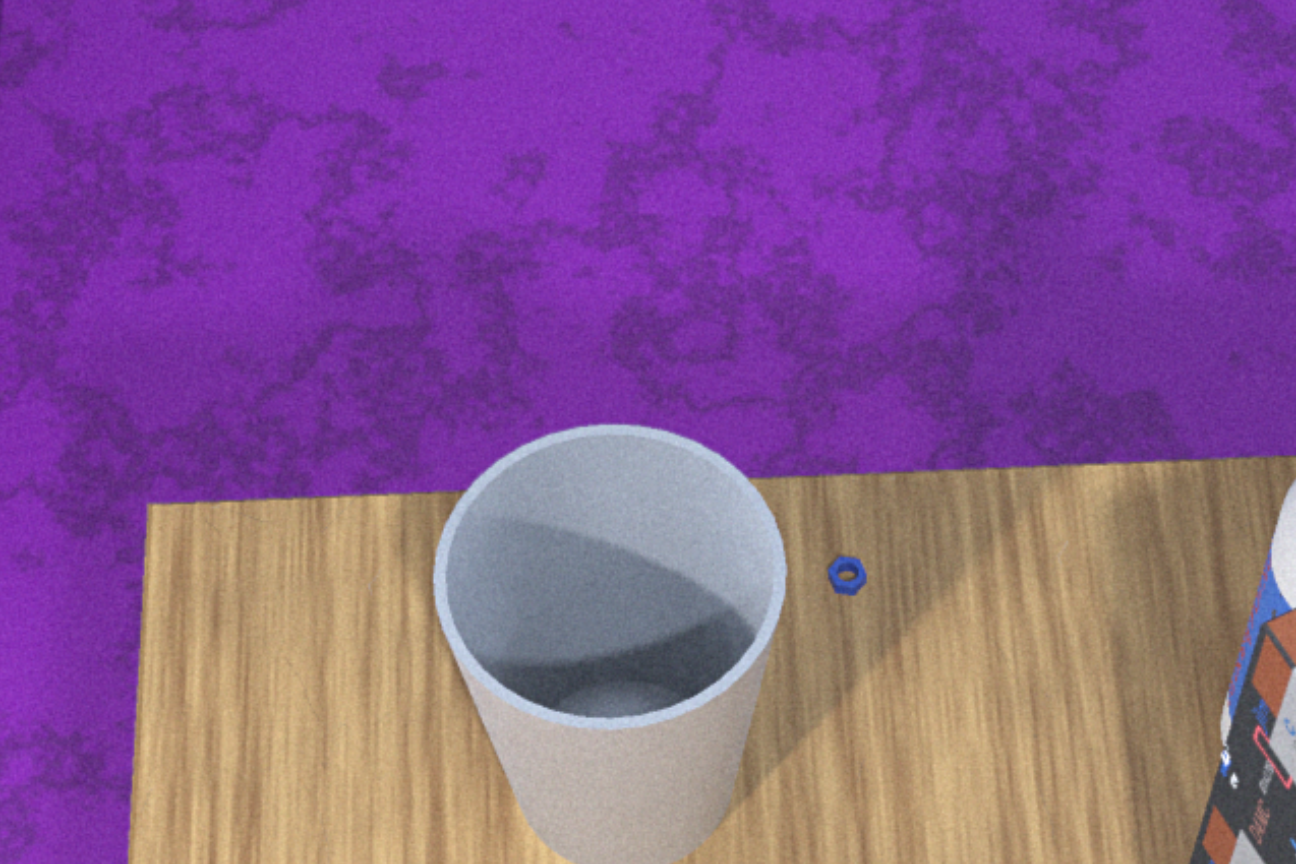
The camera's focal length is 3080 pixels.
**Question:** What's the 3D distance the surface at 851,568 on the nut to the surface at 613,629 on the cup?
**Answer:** 8 centimetres

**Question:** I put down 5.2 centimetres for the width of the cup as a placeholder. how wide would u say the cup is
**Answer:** 8.3 centimetres

